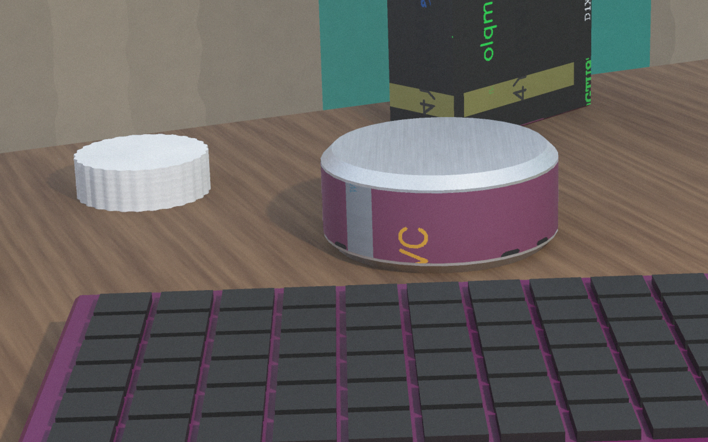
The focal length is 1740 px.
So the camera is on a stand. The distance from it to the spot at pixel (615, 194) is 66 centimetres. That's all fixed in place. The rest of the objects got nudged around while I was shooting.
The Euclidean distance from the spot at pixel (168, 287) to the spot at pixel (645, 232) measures 17 centimetres.
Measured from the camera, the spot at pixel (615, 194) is 66 centimetres away.
